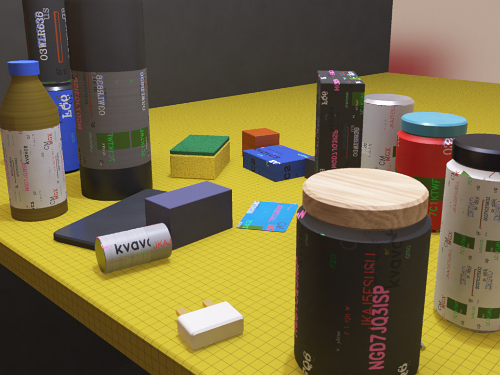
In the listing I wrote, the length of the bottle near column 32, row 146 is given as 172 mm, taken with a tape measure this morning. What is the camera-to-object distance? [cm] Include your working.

Physical span ≈ 17.2 cm, as given
Edges: (22, 60), (39, 220)
Span in pixels = √((39 - 22)² + (220 - 60)²) = 161 px
Focal length ≈ 550 px
Distance from the camera = focal length × physical span / span in pixels = 550 × 17.2 / 161 = 58.8 cm
